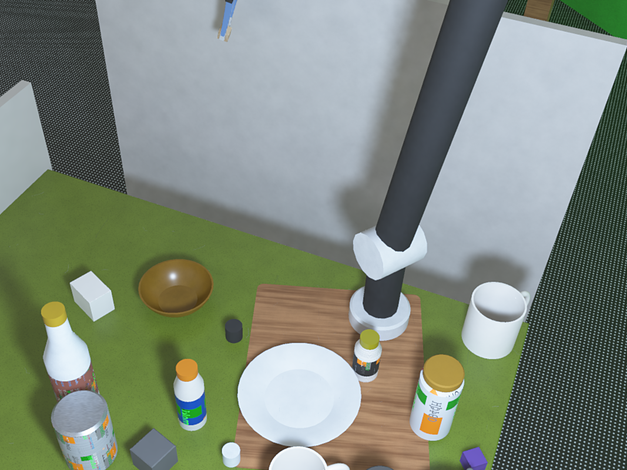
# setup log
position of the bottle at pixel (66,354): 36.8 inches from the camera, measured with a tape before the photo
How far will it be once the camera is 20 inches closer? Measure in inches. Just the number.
16.8

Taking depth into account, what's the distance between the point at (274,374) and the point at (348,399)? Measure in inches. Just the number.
4.4

